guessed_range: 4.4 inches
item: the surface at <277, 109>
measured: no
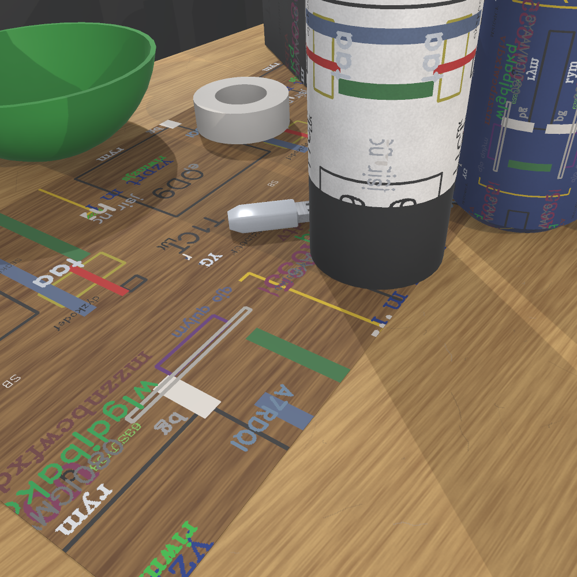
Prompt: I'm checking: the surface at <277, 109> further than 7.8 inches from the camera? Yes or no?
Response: yes

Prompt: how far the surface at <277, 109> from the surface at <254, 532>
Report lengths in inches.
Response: approximately 10.1 inches

